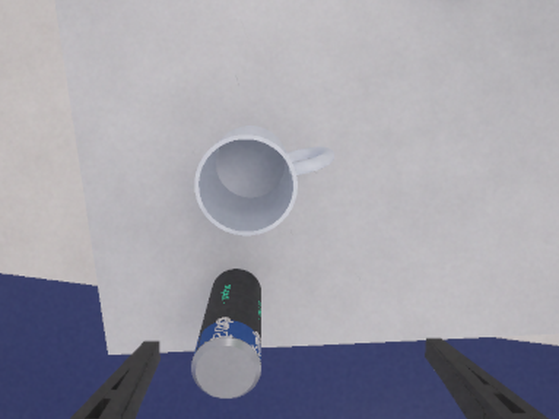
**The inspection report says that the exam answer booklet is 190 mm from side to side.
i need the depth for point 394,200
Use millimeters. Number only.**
411

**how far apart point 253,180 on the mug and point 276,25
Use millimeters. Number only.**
147

